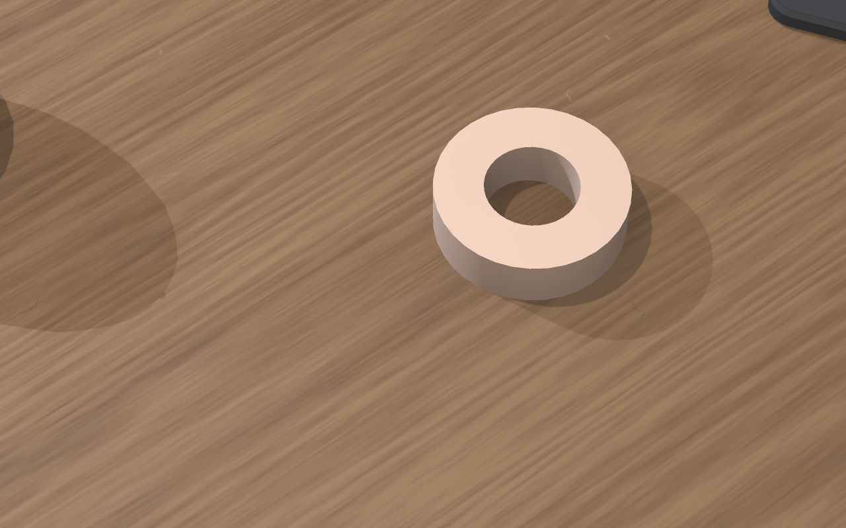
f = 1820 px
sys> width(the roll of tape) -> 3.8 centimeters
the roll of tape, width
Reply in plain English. The span of the roll of tape from edge to edge is 3.8 centimeters.
